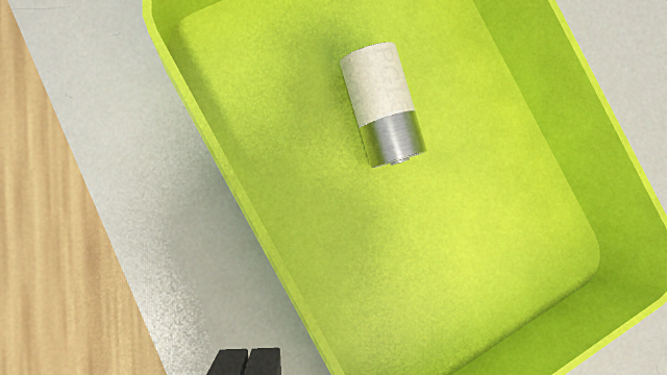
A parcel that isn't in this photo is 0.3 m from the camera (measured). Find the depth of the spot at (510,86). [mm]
254 mm
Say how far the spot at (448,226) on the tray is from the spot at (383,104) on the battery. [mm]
70 mm
